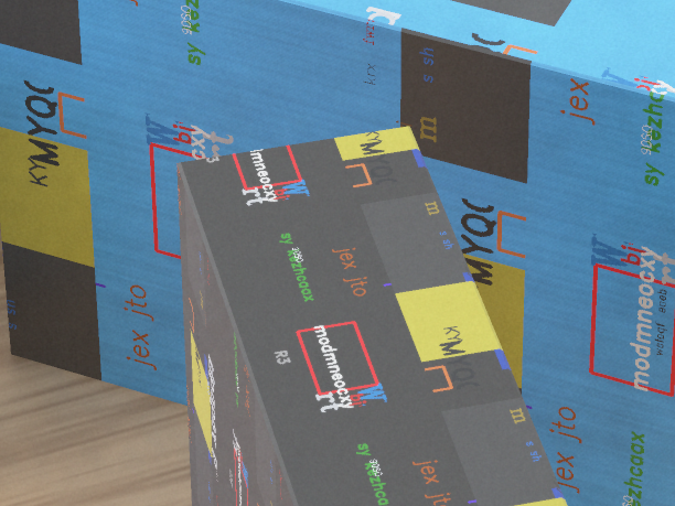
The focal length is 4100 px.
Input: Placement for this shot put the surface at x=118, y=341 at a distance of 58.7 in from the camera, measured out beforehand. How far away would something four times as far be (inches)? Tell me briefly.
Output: That comes to 234.8 in.
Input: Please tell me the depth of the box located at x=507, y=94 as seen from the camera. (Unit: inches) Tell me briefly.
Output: The camera is 52.8 in from the box located at x=507, y=94.
